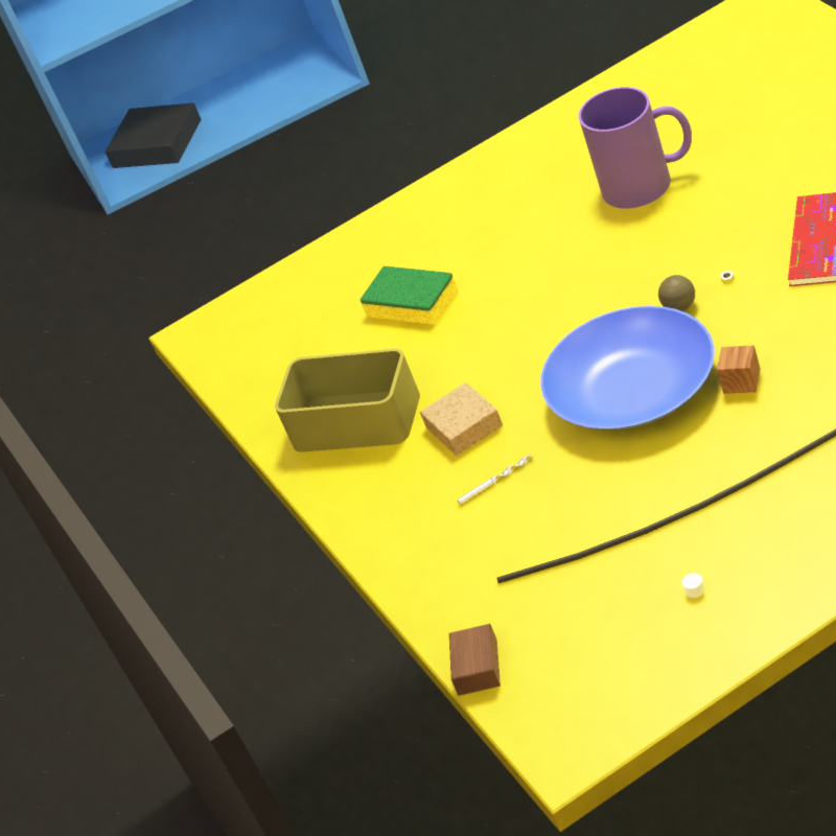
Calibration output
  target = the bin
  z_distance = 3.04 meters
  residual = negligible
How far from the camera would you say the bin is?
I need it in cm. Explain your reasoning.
Depth ≈ 304.0 cm, as given
No estimate is needed, so the answer is 304.0 cm.
